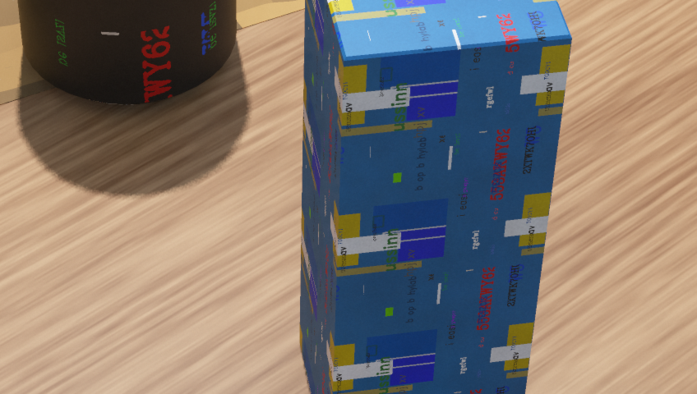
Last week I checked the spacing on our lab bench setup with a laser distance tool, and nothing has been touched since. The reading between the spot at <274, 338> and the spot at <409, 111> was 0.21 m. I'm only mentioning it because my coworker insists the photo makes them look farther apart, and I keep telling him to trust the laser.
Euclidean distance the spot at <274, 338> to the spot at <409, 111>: 0.21 m
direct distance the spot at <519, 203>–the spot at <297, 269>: 0.19 m
